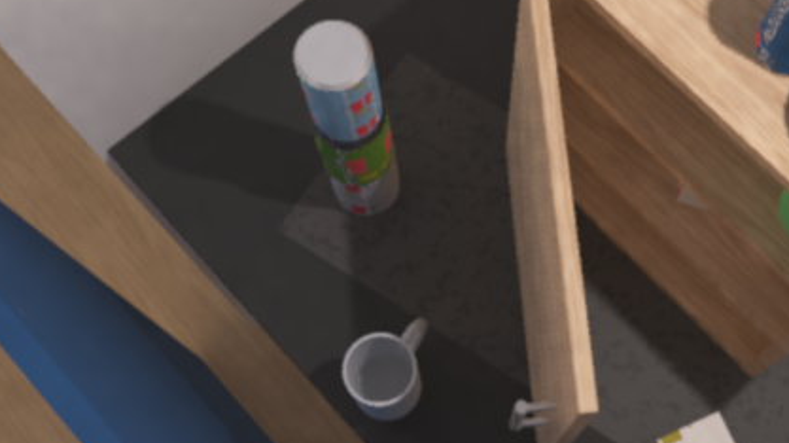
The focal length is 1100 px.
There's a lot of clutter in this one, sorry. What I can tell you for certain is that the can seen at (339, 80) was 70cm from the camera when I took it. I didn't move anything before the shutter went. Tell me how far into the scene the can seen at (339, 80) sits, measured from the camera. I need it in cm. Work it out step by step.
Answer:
Depth ~ 70.0 cm (your figure)
Answer: 70.0 cm
